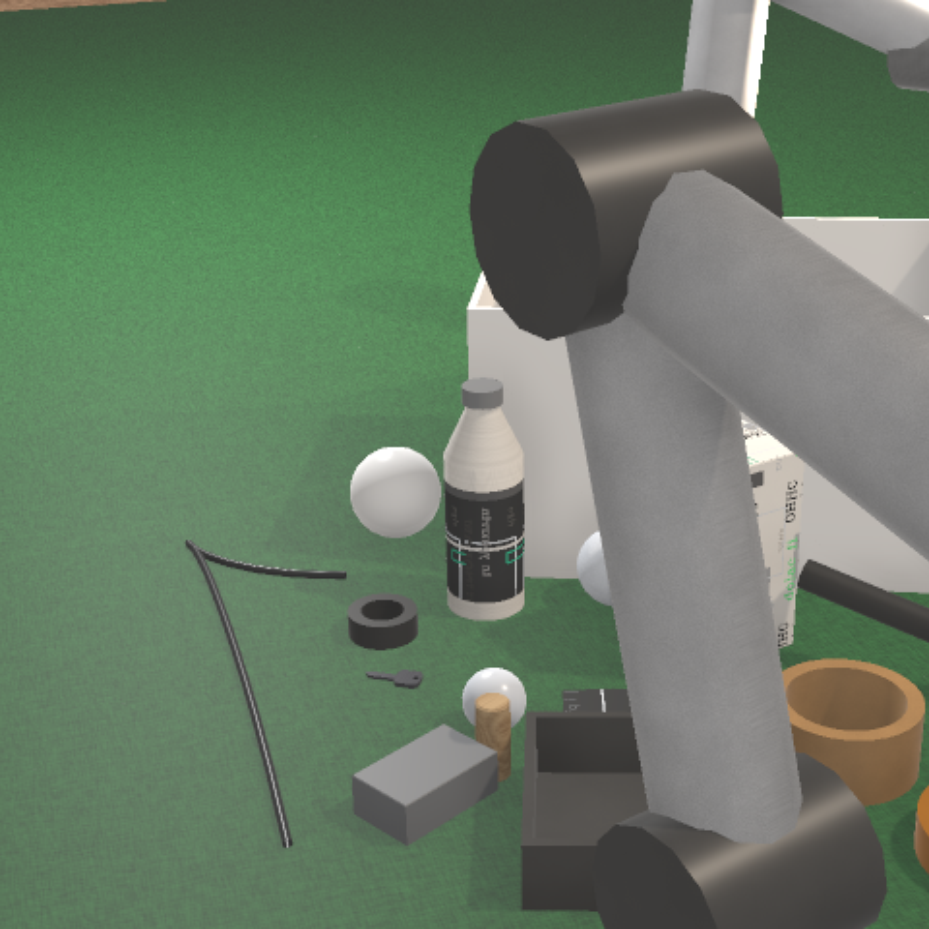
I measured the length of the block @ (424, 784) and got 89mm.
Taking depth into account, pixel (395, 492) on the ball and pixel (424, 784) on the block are 374mm apart.
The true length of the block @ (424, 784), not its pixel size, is 89mm.
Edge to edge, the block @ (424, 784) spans 55mm.
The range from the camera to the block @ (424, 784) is 1049mm.
